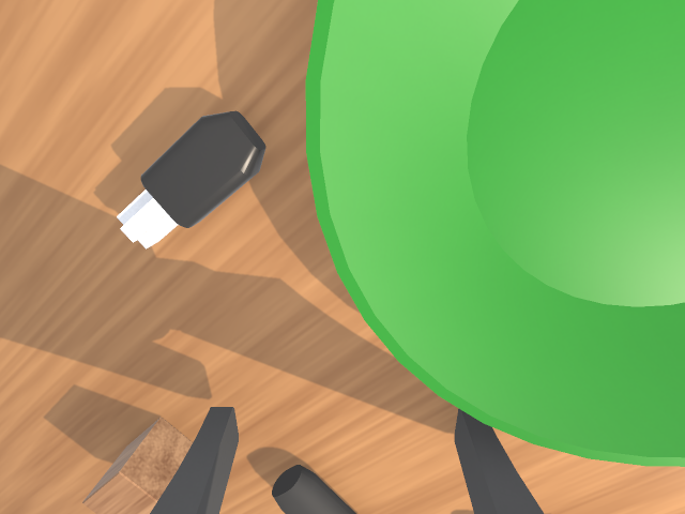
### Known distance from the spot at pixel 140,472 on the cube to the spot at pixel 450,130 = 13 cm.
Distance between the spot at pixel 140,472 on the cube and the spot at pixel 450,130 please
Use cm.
13 cm

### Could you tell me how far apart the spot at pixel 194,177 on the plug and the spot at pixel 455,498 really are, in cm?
around 12.8 cm

